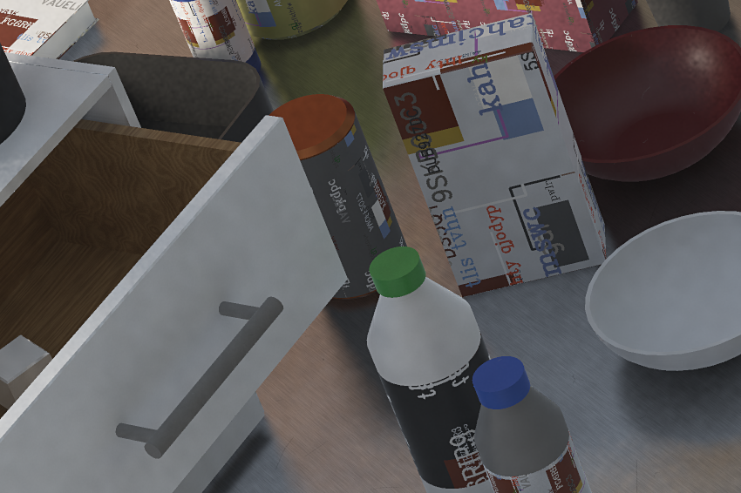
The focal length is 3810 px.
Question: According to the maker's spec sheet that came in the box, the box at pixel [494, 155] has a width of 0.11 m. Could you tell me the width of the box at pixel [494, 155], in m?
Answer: 0.11 m

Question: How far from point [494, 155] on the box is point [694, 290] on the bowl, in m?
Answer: About 0.16 m

